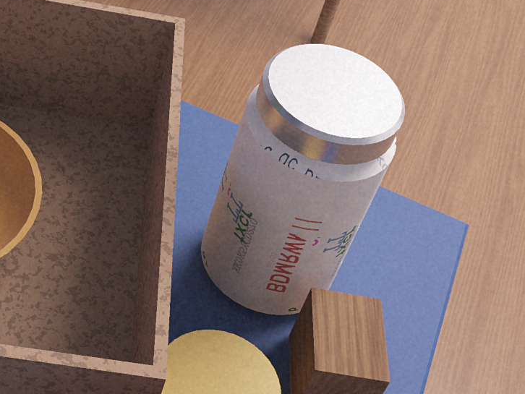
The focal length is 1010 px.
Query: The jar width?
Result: Something like 0.061 m.
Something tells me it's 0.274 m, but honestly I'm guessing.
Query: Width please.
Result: 0.061 m, roughly.
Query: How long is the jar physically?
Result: That's around 0.124 m.
